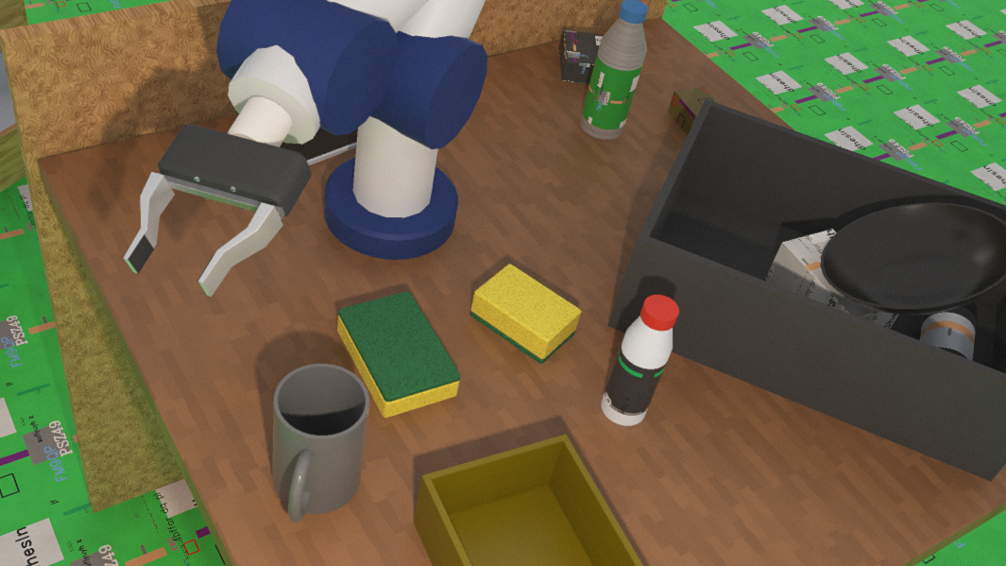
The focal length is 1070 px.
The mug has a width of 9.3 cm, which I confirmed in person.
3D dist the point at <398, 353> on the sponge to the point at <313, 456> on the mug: 23.7 cm
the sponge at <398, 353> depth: 129.2 cm
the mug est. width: 9.3 cm
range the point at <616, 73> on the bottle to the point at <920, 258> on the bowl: 51.8 cm
